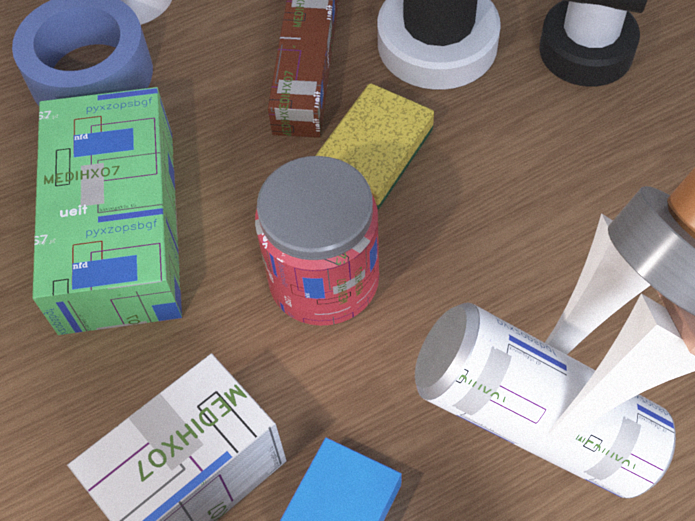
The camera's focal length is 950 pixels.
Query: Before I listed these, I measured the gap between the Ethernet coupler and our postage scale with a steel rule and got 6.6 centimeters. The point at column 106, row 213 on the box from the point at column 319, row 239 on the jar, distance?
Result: approximately 18.4 centimeters
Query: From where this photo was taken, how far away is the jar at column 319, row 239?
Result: approximately 65.5 centimeters
